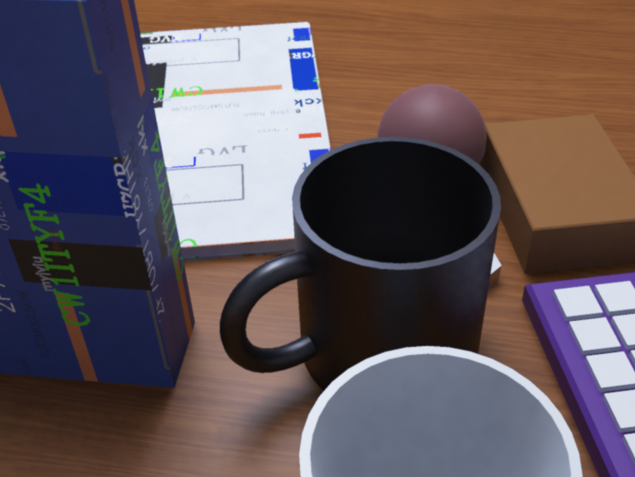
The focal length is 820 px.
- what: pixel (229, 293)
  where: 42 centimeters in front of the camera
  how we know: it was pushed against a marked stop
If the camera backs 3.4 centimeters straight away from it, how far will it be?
45.4 centimeters
